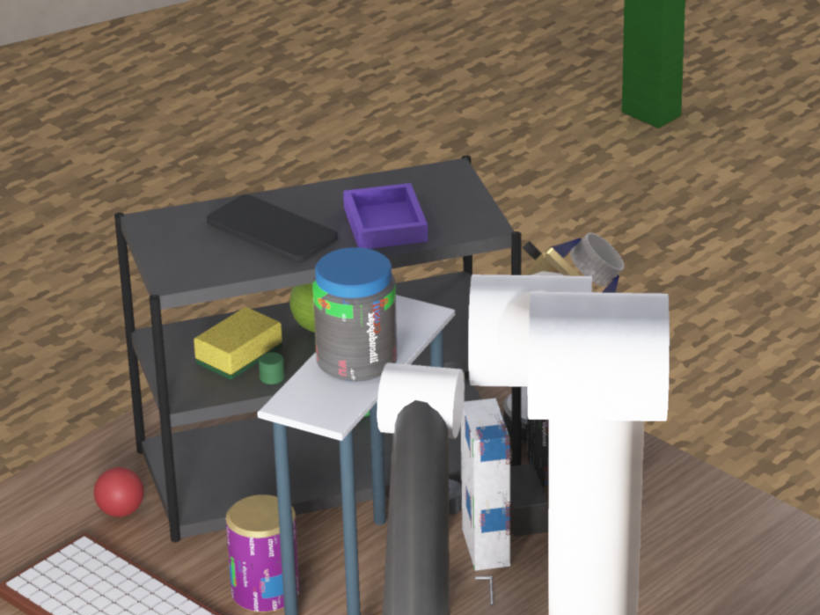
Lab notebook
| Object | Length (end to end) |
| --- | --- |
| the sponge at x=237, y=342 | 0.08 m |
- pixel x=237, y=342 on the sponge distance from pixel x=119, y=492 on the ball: 0.18 m.
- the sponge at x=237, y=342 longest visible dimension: 0.08 m.
